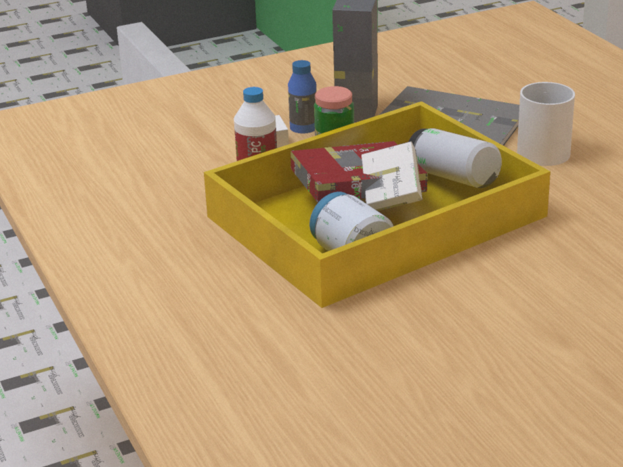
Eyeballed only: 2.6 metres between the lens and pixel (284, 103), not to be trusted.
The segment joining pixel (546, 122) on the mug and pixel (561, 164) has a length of 0.08 metres.
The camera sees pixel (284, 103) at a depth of 2.24 metres.
